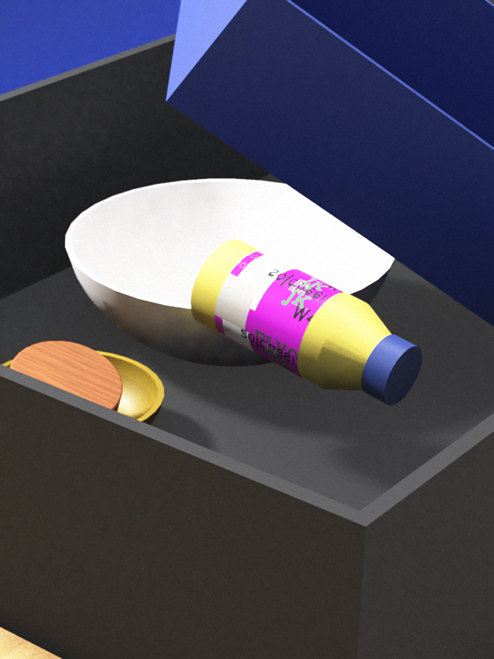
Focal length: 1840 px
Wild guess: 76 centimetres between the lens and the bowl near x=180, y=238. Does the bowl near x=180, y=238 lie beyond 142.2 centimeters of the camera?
No.
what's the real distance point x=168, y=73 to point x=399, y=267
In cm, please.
18.2 centimeters.
